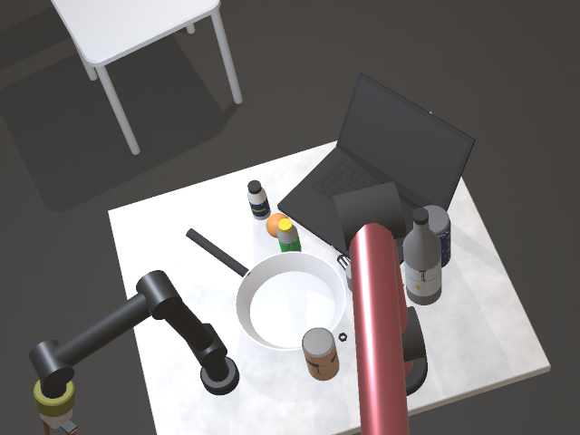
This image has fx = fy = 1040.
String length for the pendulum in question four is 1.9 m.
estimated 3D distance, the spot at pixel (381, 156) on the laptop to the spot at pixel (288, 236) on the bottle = 0.31 m
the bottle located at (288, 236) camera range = 2.25 m
